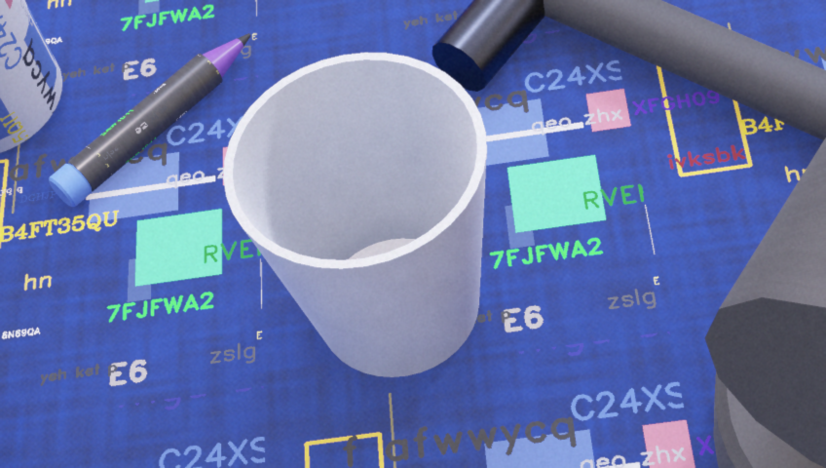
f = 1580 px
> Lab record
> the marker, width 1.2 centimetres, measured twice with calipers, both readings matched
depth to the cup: 47 centimetres.
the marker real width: 1.2 centimetres.
